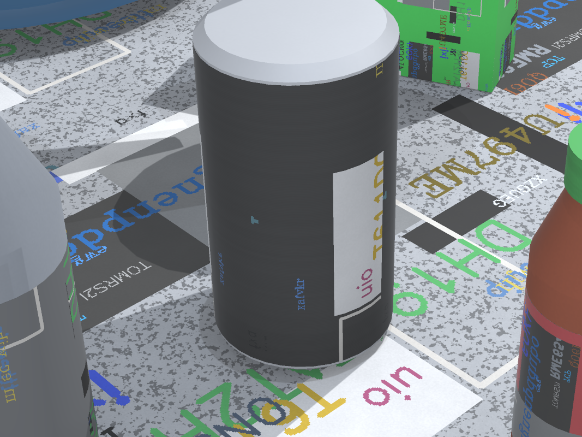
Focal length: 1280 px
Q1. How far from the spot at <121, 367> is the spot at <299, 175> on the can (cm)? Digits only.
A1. 10.8

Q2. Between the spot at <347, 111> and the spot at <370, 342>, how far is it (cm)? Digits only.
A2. 9.9

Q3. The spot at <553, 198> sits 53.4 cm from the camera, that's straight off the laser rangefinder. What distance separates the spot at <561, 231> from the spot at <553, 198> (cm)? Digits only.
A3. 18.9

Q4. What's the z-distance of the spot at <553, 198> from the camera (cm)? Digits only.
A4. 53.4

